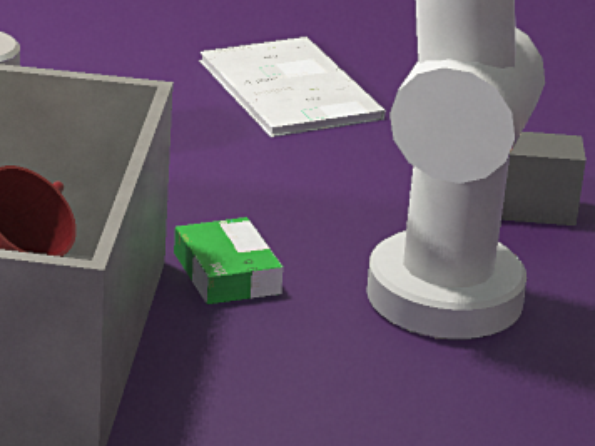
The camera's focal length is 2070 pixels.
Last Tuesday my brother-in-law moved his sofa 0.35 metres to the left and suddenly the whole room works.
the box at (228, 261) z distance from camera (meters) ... 1.71
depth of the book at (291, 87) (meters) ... 2.03
